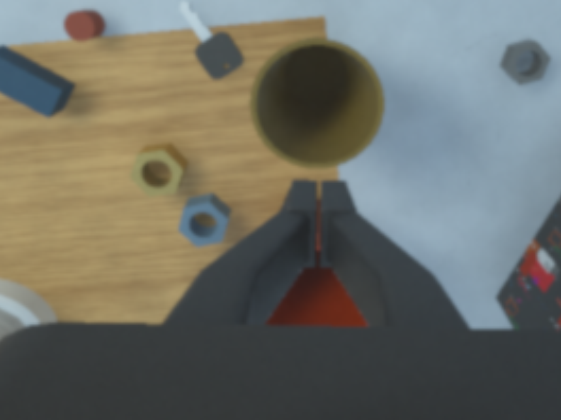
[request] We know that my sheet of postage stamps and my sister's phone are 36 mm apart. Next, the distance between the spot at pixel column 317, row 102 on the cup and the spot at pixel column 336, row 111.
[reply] 27 mm
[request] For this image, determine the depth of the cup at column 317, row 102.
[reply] 339 mm
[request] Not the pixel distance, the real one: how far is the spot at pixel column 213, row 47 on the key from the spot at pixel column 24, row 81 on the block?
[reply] 120 mm
